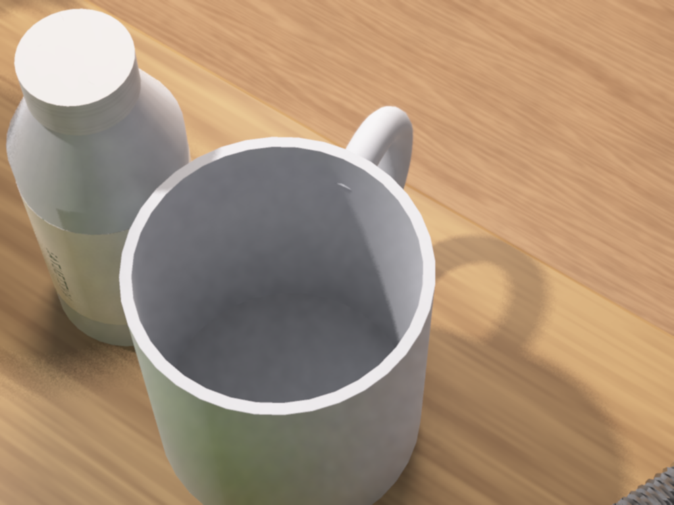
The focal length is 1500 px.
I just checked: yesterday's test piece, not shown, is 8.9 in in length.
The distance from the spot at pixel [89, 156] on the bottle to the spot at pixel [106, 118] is 0.5 in.
